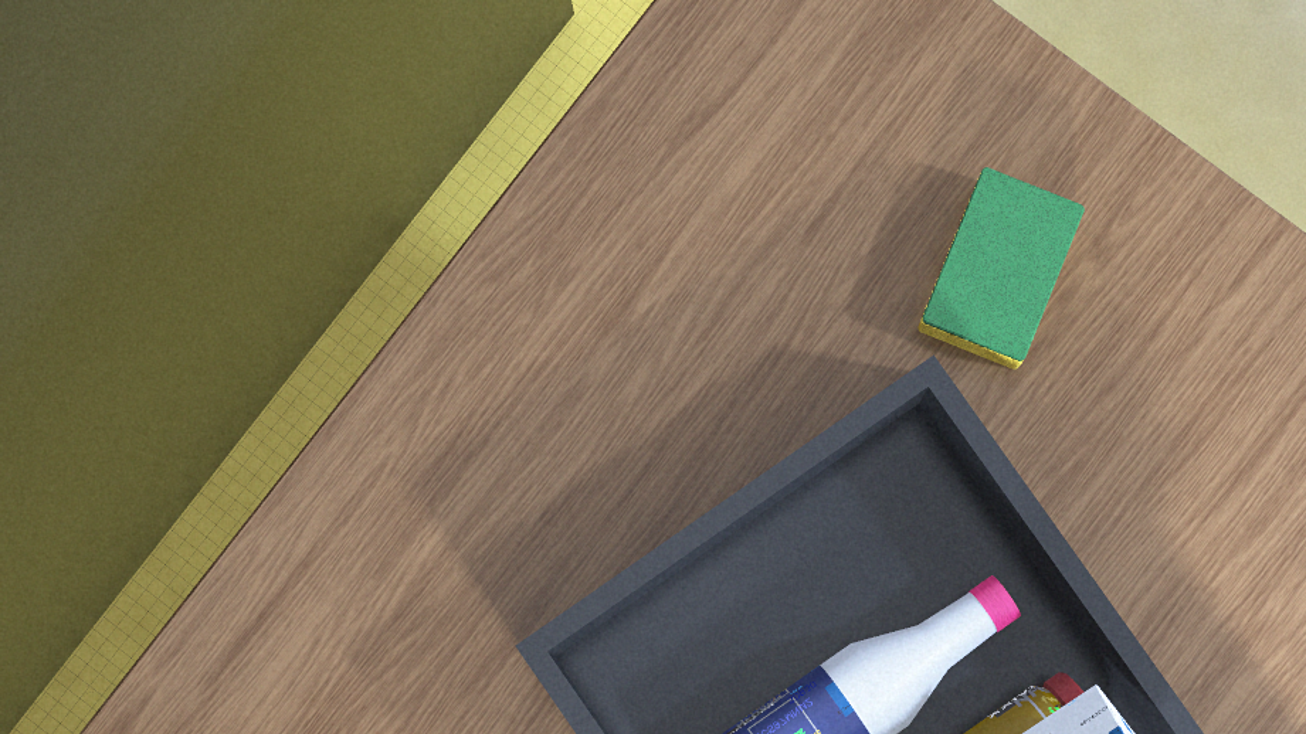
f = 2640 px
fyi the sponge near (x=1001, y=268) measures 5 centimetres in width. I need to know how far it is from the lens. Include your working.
Physical span ~ 5.0 cm (given)
Edges: (950, 248), (1052, 288)
Span in the image = sqrt((1052 - 950)**2 + (288 - 248)**2) = 110 px
Distance = focal length * physical span / span in the image = 2640 * 5.0 / 110 = 120.0 cm
